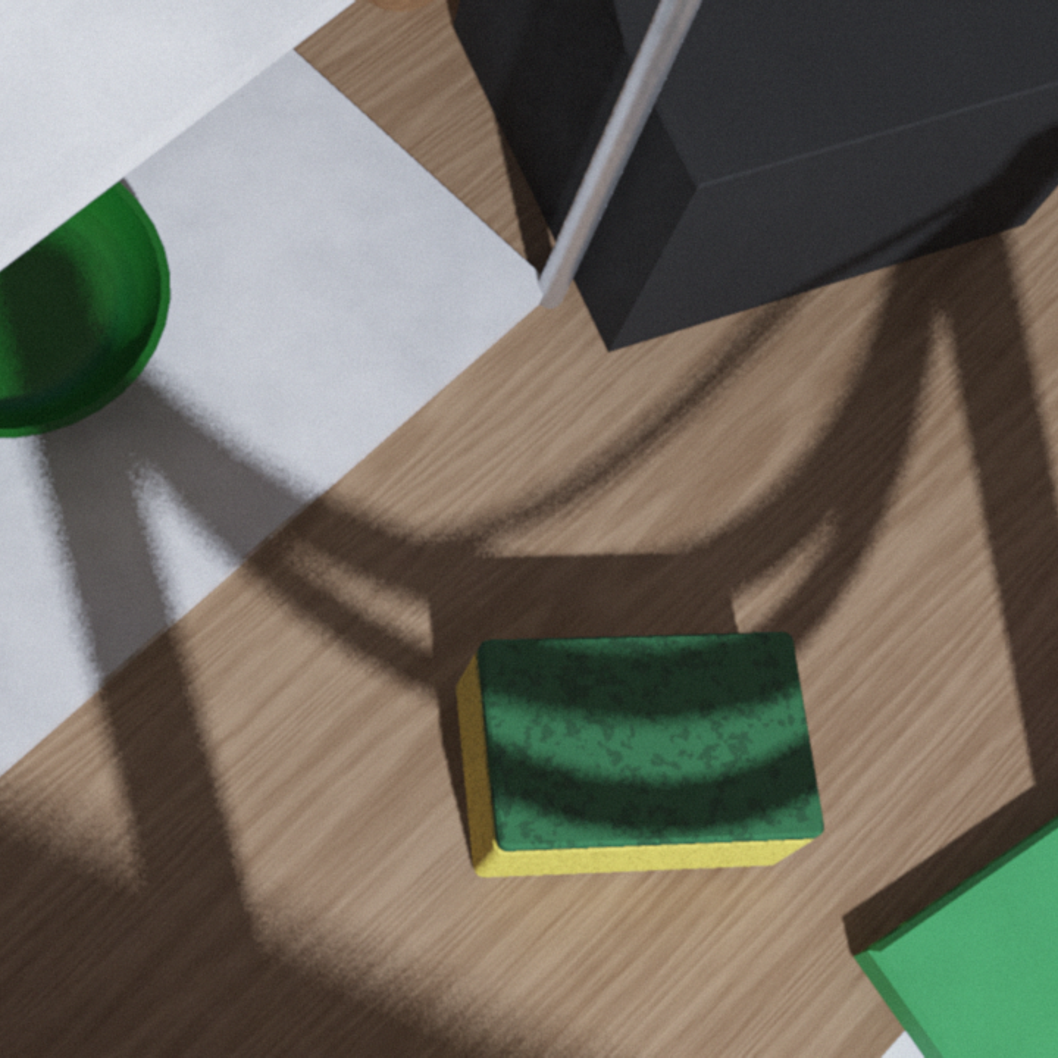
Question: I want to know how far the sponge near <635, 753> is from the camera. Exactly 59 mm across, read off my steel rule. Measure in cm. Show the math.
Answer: Physical size ≈ 5.9 cm (your figure)
Endpoints: (634, 636), (644, 868)
Apparent size = sqrt((644 - 634)^2 + (868 - 636)^2) = 232 px
Focal length ≈ 1860 px
Depth = focal length * physical size / apparent size = 1860 * 5.9 / 232 = 47.3 cm
